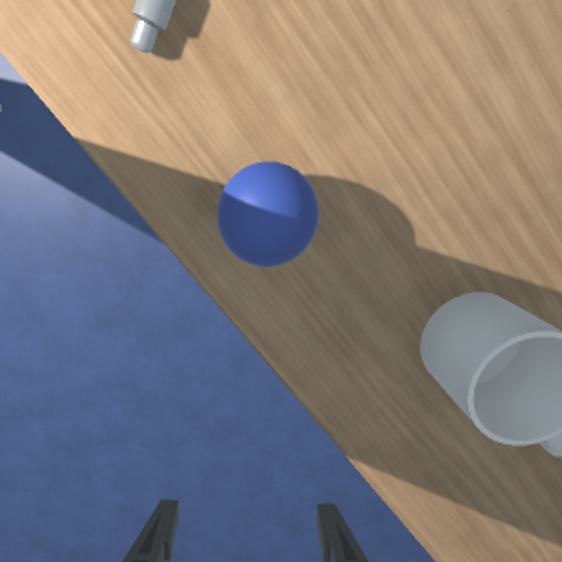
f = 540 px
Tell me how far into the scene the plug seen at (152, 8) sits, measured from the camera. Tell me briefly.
Estimated at 11.6 in.
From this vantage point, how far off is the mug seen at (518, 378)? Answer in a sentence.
It's roughly 14.2 in from the lens.
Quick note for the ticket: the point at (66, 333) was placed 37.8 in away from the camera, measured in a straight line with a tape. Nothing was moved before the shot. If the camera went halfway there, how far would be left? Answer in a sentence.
Going by the figure you gave, it's 18.9 in.
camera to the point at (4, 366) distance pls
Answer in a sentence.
It's 37.9 in away.
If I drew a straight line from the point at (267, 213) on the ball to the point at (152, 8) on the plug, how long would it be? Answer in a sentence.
I get 4.7 in.
